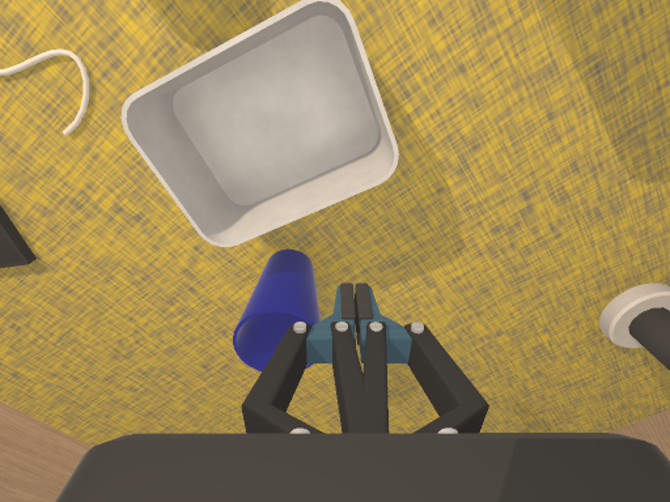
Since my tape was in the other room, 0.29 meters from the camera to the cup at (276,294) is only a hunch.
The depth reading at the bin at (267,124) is 0.3 meters.
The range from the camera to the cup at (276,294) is 0.28 meters.
